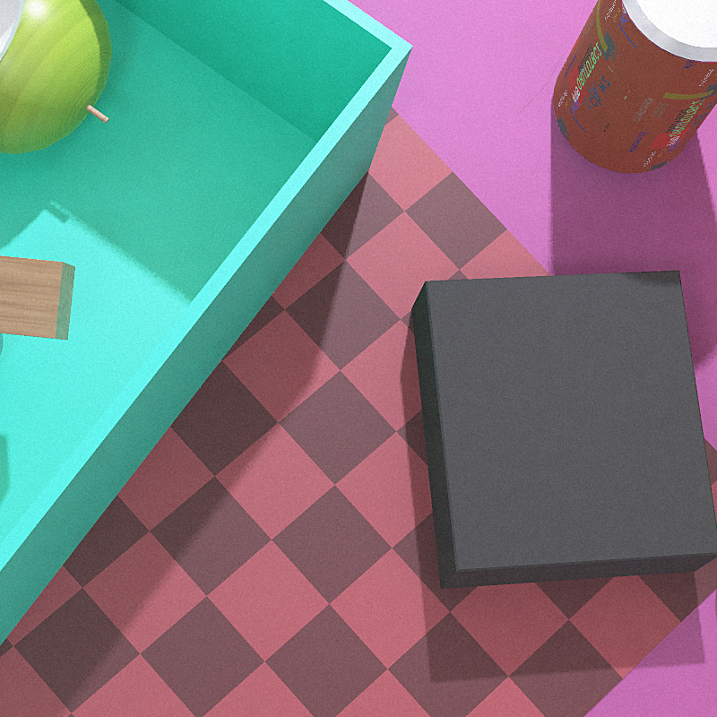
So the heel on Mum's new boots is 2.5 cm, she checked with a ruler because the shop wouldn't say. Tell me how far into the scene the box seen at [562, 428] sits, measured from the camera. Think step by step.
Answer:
Actual size ≈ 11.4 cm
Edge pixels: (425, 440), (699, 411)
Apparent size = √((699 - 425)² + (440 - 411)²) = 276 px
Focal length ≈ 1940 px
Distance = focal length × actual size / apparent size = 1940 × 11.4 / 276 = 80.1 cm
